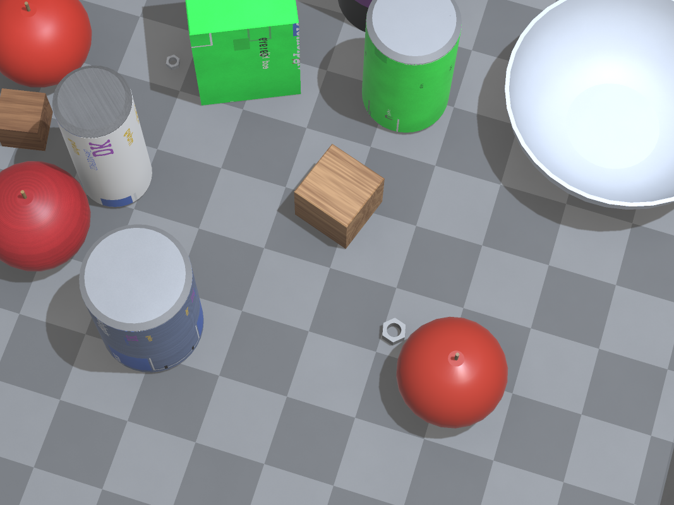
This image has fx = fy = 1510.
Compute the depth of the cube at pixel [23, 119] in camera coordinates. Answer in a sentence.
Measured from the camera, the cube at pixel [23, 119] is 1106 millimetres away.

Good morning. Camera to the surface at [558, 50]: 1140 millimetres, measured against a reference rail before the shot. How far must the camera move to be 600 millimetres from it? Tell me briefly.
Going by the figure you gave, it's 540 millimetres.

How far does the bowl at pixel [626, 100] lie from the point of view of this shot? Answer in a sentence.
The bowl at pixel [626, 100] has a depth from the camera of 1147 millimetres.

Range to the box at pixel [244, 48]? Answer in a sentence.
The scene depth at the box at pixel [244, 48] is 1069 millimetres.

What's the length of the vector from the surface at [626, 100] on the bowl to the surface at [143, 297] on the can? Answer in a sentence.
As the crow flies, the surface at [626, 100] on the bowl to the surface at [143, 297] on the can is 411 millimetres.

